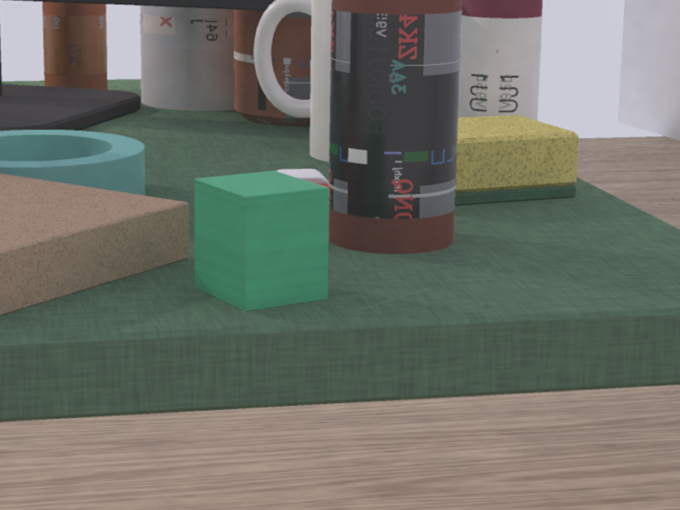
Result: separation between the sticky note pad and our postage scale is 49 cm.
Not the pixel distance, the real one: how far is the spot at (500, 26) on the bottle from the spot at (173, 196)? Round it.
19 cm
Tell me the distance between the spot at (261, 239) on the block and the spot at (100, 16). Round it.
Straight line: 57 cm.
